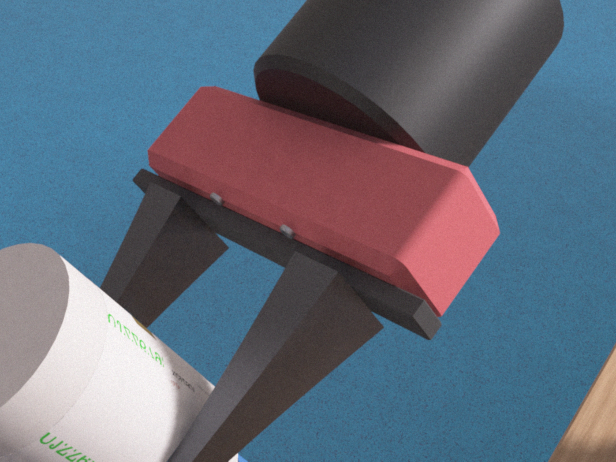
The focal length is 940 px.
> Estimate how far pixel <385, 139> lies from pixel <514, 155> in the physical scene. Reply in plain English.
The Euclidean distance from pixel <514, 155> to pixel <385, 139> measures 251.4 centimeters.
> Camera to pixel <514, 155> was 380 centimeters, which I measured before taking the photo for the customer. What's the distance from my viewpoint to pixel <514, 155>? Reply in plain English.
The scene depth at pixel <514, 155> is 380 centimeters.
